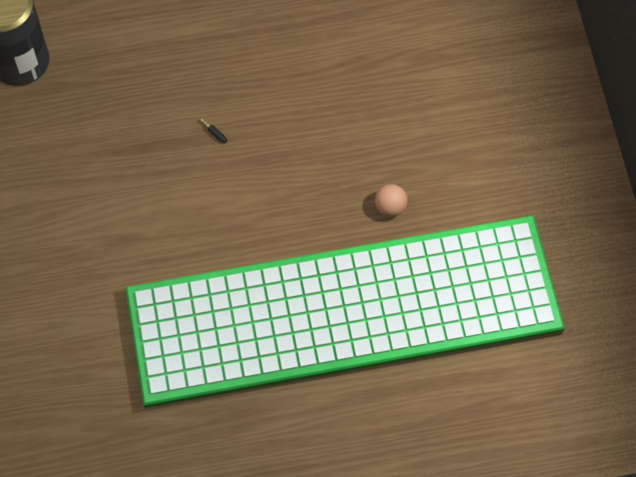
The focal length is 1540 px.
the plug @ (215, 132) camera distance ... 1.7 m.
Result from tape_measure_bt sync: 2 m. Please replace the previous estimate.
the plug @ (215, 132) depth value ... 2 m.
